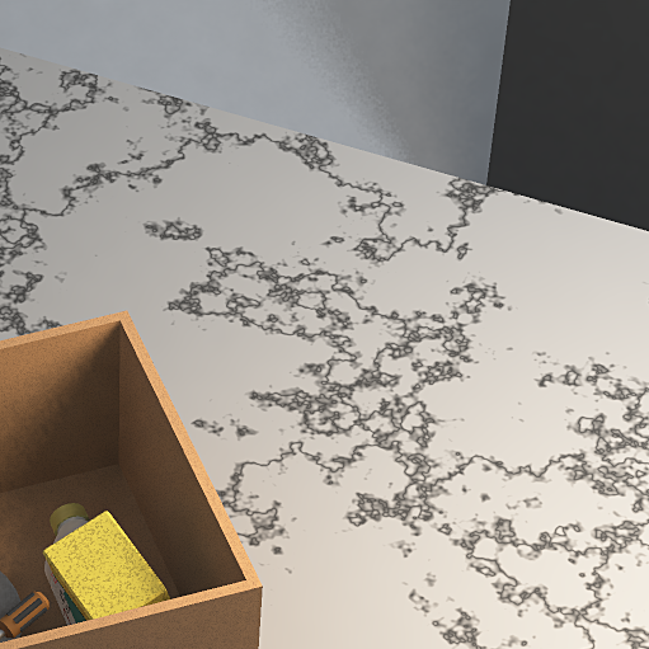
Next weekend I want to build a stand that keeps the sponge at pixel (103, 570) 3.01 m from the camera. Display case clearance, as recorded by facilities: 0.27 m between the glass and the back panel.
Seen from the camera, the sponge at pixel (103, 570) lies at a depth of 2.26 m.
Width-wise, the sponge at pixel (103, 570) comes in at 0.06 m.
